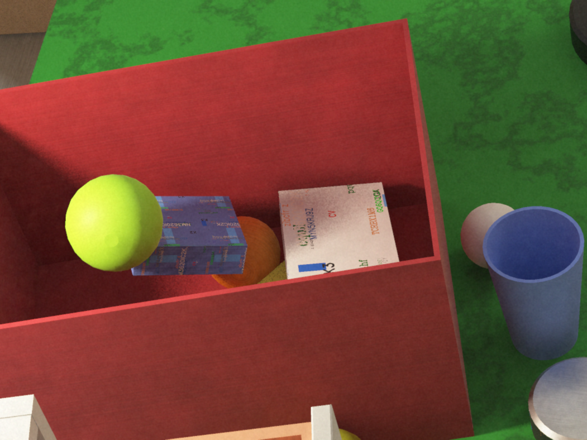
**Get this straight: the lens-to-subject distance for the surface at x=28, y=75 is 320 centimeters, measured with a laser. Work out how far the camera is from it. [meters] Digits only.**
3.2

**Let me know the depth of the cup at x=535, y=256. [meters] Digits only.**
1.4

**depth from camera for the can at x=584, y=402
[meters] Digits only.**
1.33

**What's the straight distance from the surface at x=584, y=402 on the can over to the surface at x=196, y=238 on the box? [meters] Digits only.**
0.34

